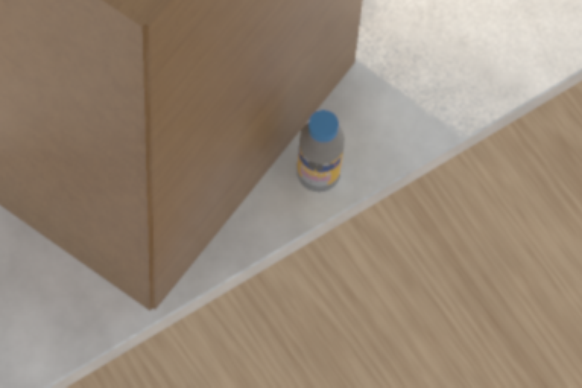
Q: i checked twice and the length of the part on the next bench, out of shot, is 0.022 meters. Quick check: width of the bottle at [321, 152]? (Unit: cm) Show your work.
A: Distance from the camera ≈ 276.8 cm
Opposite edges: (300, 148), (342, 152)
Apparent size = sqrt((342 - 300)^2 + (152 - 148)^2) = 42 px
Focal length ≈ 2760 px
Real size = distance from the camera * apparent size / focal length = 276.8 * 42 / 2760 = 4.2 cm
